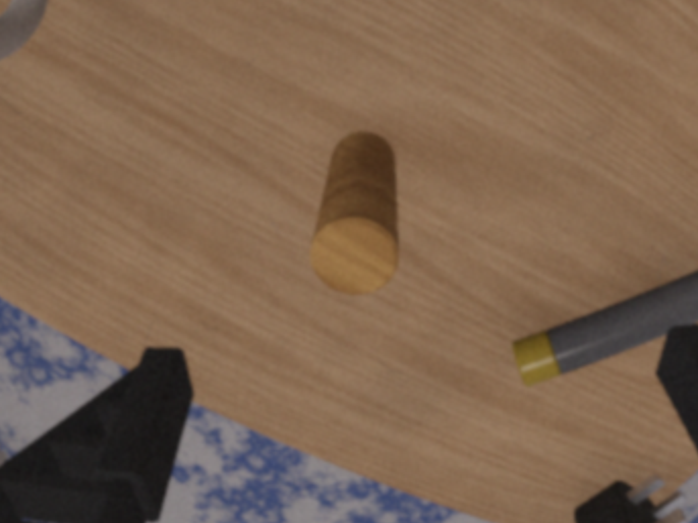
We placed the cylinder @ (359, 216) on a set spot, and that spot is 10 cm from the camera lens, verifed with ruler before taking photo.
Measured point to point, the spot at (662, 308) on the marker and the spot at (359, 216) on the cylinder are 9 cm apart.
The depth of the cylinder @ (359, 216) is 10 cm.
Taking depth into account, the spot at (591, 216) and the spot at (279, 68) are 8.1 cm apart.
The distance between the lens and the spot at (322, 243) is 10.1 cm.
